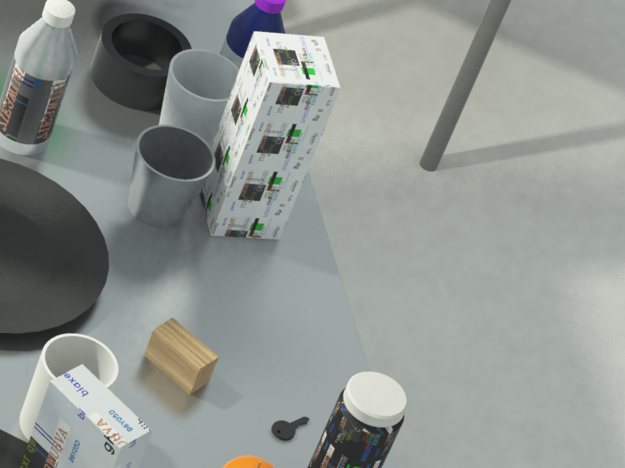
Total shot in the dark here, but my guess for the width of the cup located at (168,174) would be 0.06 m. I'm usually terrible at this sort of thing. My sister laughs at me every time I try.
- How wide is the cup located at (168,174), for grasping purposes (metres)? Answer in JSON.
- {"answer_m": 0.07}
